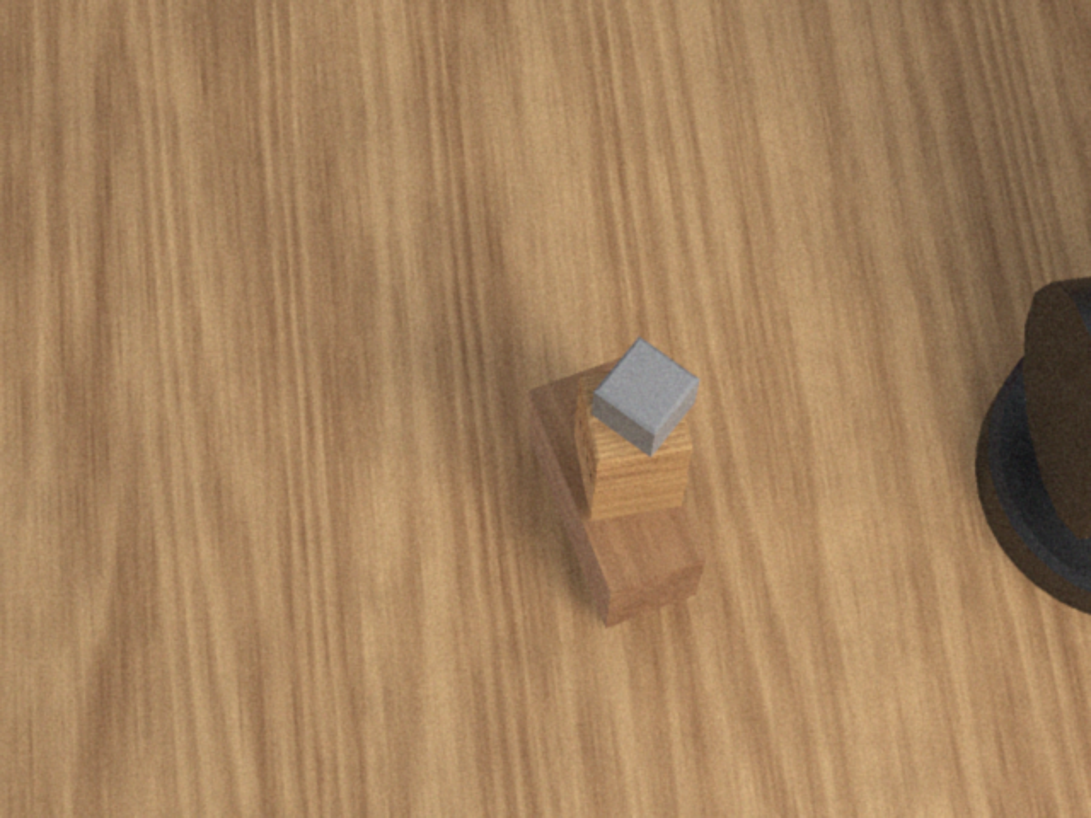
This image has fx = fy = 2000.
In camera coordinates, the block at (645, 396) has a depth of 72.5 centimetres.
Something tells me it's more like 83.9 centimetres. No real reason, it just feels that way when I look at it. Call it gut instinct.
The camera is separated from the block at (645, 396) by 72.5 centimetres.
